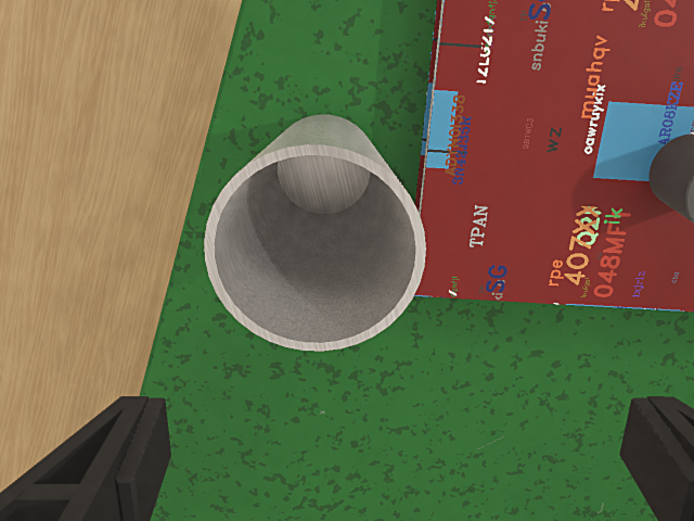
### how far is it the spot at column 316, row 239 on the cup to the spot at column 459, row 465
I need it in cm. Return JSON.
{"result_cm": 16}

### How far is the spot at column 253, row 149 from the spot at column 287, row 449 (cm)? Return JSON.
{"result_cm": 16}

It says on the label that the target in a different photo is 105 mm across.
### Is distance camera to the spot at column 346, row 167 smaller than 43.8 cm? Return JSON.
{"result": true}

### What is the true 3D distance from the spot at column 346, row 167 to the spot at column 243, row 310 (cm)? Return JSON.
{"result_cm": 10.6}

